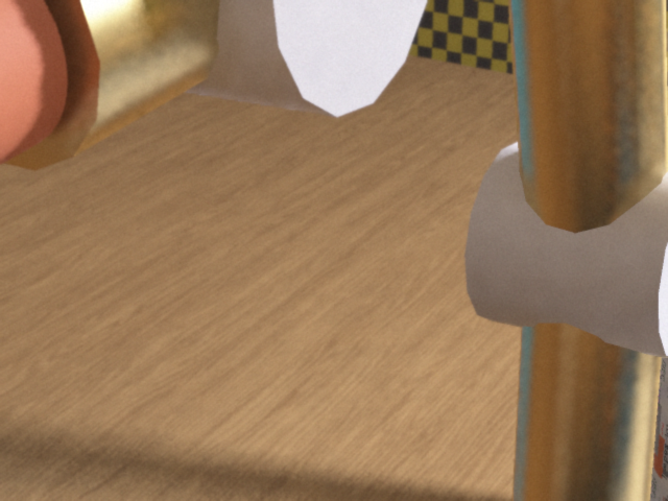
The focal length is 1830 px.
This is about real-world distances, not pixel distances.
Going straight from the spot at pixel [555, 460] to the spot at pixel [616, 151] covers 0.126 m.
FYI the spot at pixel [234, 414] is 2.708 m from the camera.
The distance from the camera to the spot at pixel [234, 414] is 2.708 m.
